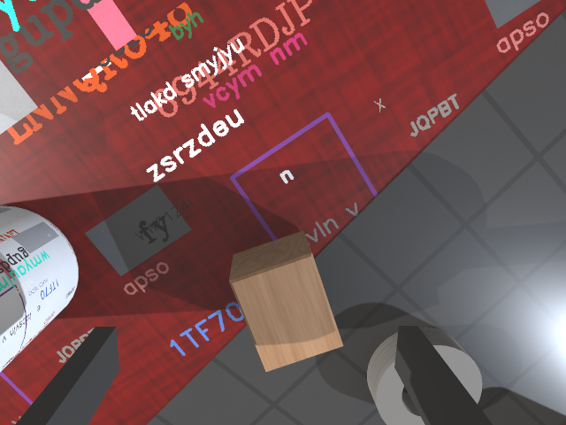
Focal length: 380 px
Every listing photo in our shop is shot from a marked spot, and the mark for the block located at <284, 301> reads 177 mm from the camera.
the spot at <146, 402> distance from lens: 228 mm
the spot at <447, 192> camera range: 207 mm
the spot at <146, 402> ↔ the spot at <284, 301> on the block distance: 121 mm
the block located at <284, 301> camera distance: 177 mm
